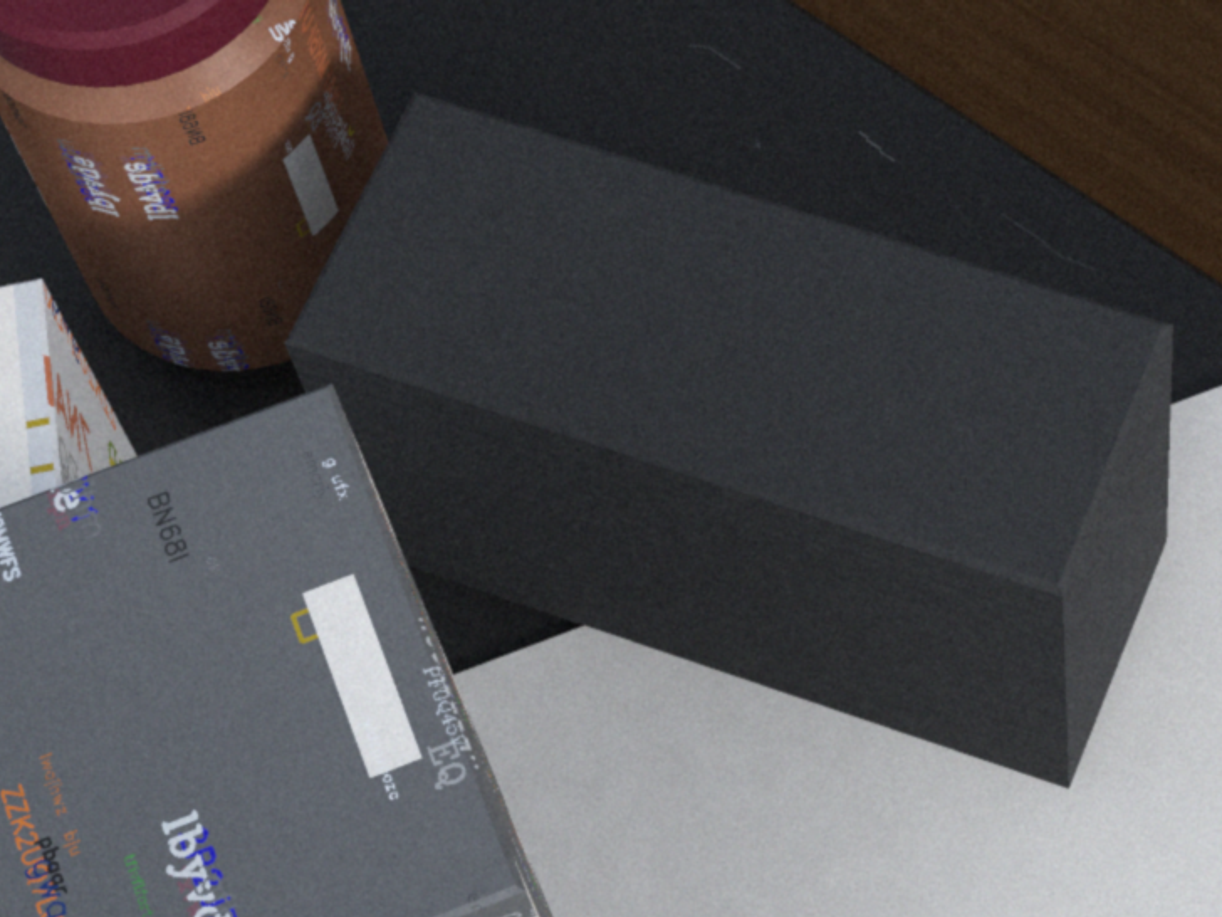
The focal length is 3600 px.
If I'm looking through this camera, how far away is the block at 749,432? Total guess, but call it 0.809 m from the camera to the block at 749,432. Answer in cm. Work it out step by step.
Actual span ≈ 15.2 cm
Opposite edges: (314, 288), (1155, 568)
Span in the image = √((1155 − 314)² + (568 − 288)²) = 886 px
Distance = focal length × actual span ÷ span in the image = 3600 × 15.2 ÷ 886 = 61.8 cm
